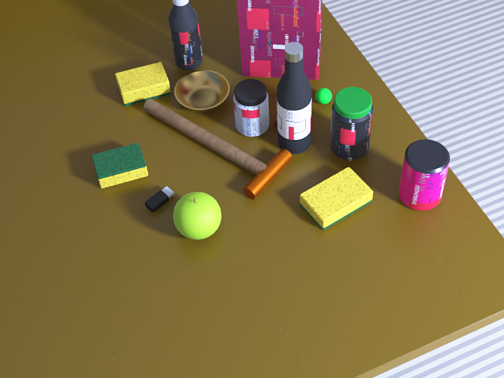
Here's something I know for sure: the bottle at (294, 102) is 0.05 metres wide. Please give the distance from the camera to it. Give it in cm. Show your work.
Actual size = 5.0 cm, as given
Opposite edges: (277, 98), (310, 98)
Size in pixels = 310 - 277 = 33 px
Focal length ~ 840 px
Distance from the camera = focal length * actual size / size in pixels = 840 * 5.0 / 33 = 127.3 cm
